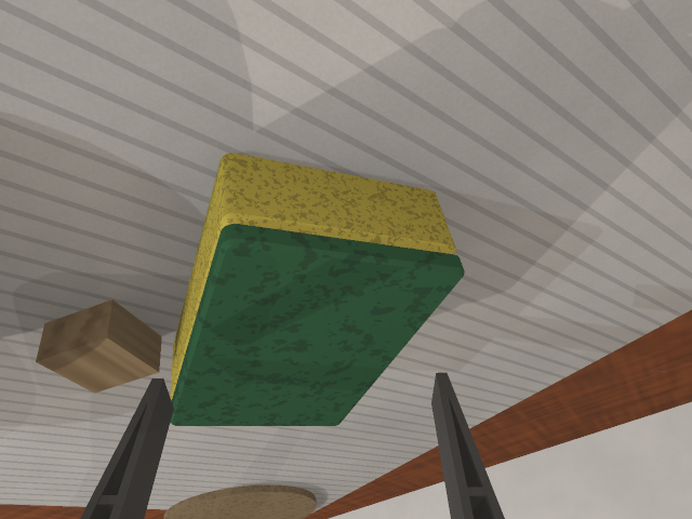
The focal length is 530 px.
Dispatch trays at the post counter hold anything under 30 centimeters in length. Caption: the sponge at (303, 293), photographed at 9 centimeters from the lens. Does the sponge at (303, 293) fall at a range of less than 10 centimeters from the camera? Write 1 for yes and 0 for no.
1
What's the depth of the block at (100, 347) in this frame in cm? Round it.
11 centimeters.
